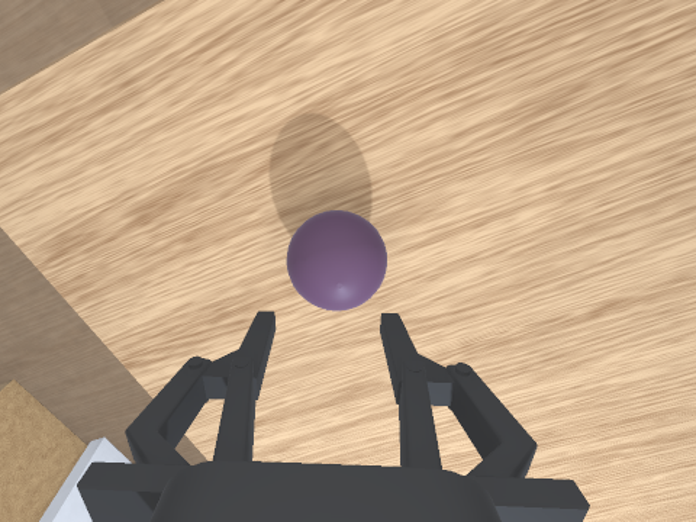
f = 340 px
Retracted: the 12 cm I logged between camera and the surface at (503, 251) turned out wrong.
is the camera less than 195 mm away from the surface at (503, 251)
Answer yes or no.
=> No
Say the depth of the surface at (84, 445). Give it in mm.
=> 1431
